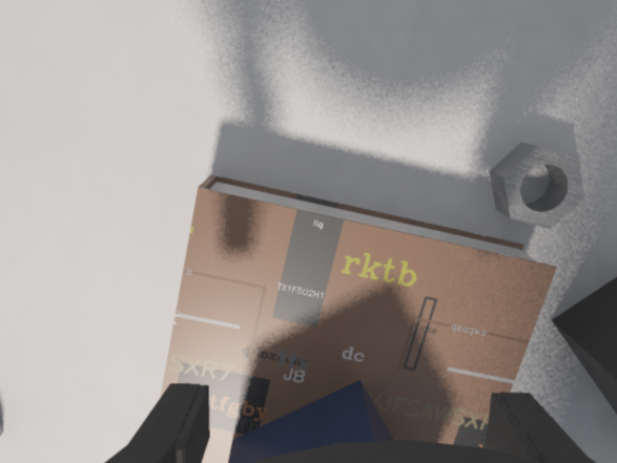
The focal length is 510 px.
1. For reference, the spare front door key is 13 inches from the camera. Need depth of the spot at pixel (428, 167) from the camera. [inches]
7.2
